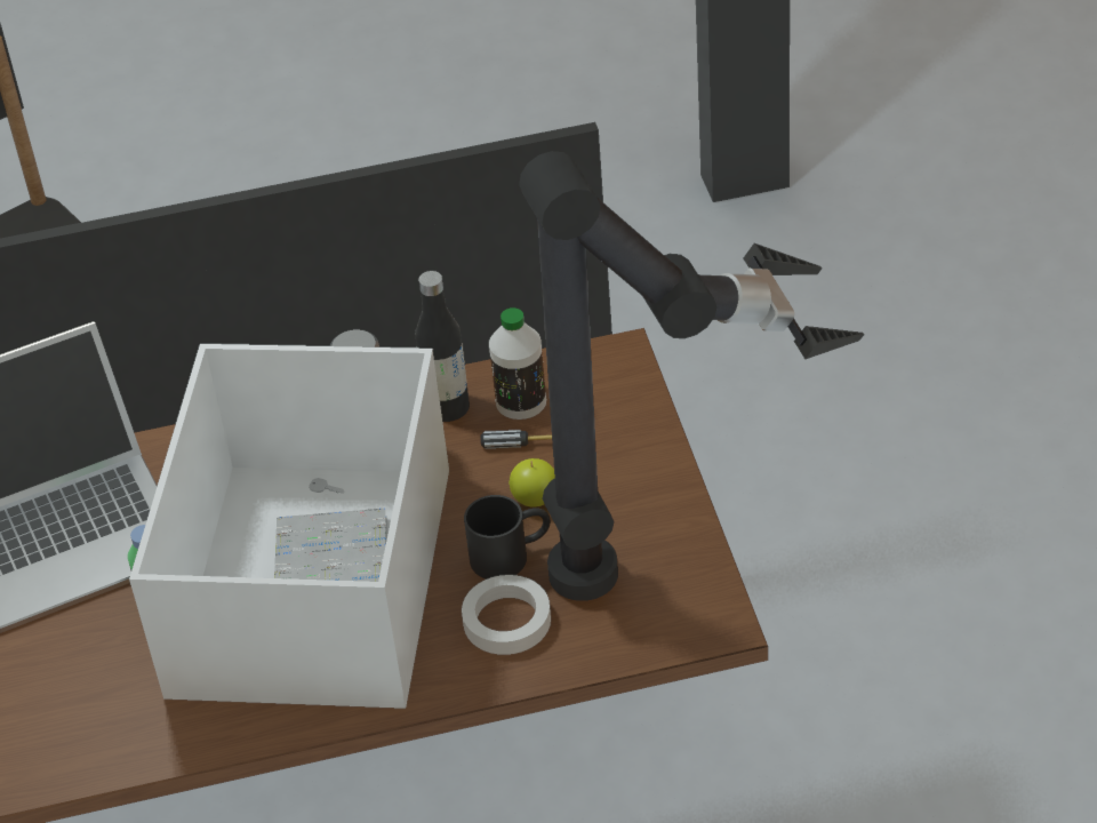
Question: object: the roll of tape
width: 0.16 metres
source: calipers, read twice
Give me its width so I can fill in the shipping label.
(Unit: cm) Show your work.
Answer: Physical span: about 16.0 cm, as given
Answer: 16.0 cm
